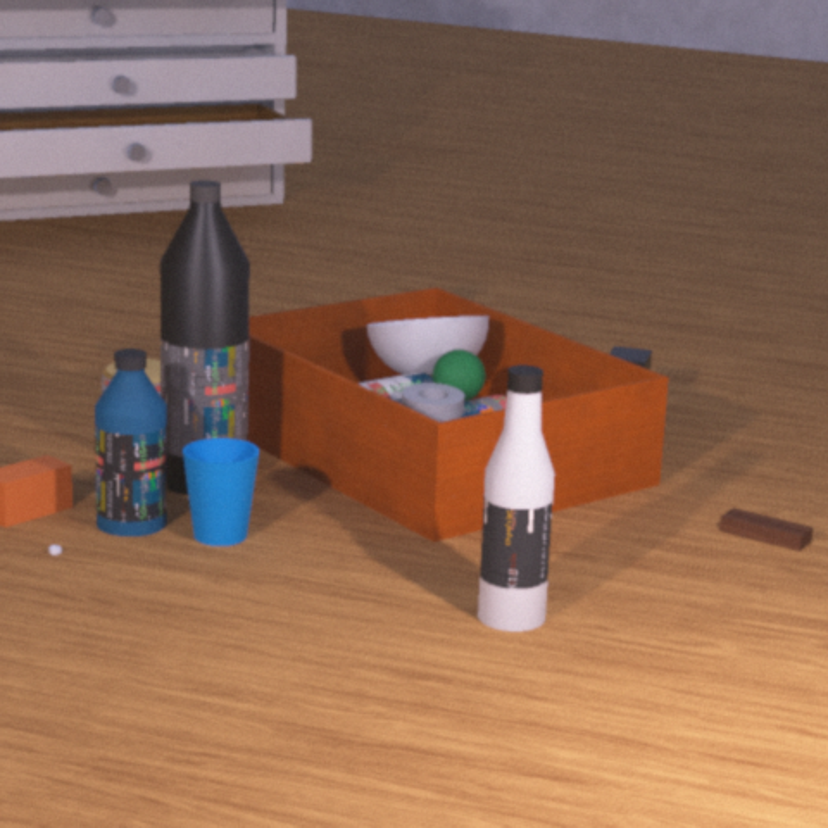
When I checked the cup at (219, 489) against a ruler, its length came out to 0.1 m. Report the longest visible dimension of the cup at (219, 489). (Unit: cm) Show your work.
True span = 10.0 cm (from the question)
No estimate is needed, so the answer is 10.0 cm.
